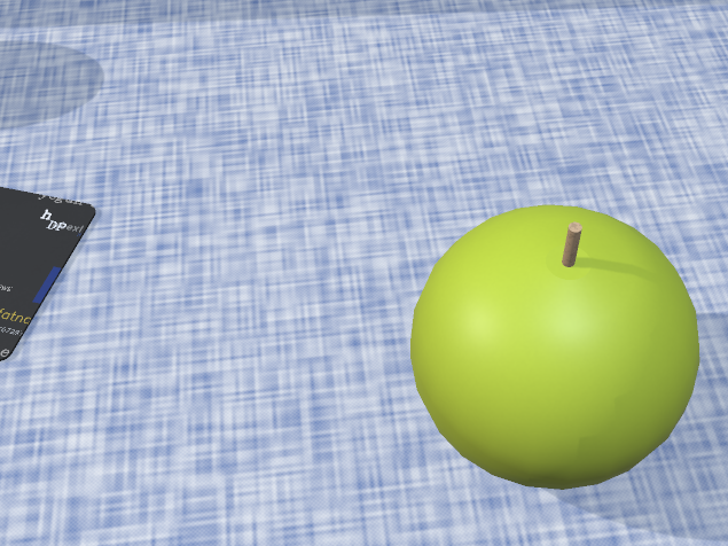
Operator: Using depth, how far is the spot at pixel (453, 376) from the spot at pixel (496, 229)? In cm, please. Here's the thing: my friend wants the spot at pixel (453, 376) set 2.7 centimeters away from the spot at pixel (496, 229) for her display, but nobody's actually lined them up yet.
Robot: about 3.2 cm
